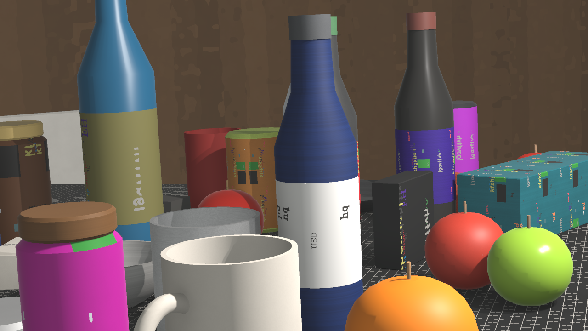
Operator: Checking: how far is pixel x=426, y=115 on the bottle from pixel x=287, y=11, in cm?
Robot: About 318.7 cm.
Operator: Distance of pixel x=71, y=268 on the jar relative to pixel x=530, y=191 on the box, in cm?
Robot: Around 53.8 cm.
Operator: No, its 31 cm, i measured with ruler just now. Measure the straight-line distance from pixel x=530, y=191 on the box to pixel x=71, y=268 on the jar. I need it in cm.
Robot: I get 31 cm.
